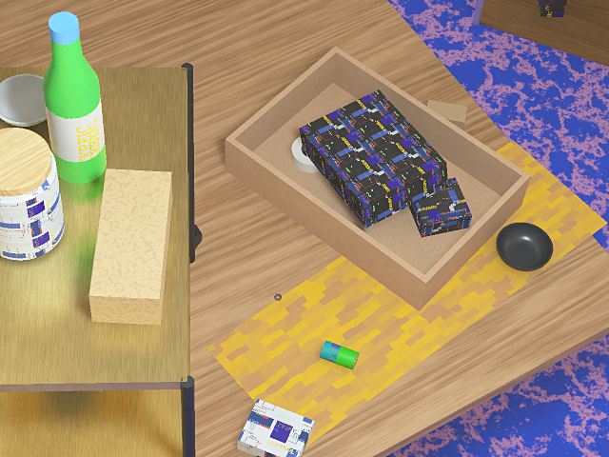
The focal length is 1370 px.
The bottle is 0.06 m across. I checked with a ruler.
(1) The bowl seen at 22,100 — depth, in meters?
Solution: 1.7 m
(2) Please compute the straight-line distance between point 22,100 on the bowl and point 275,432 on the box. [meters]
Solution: 0.58 m
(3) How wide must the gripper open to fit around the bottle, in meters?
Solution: 0.06 m
